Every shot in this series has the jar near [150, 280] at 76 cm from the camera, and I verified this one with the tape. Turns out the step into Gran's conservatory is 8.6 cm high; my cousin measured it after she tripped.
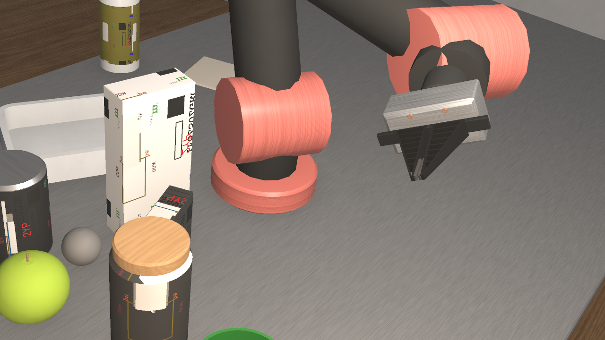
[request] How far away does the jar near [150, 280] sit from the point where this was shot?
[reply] 76 cm
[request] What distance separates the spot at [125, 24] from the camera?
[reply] 140.3 cm
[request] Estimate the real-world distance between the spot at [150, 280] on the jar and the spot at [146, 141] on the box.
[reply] 26.3 cm
